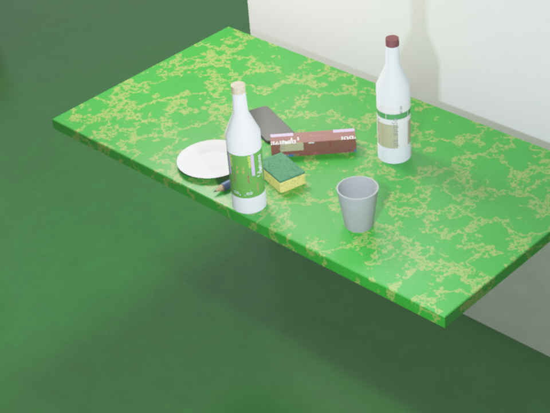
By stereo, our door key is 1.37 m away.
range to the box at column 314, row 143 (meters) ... 3.01
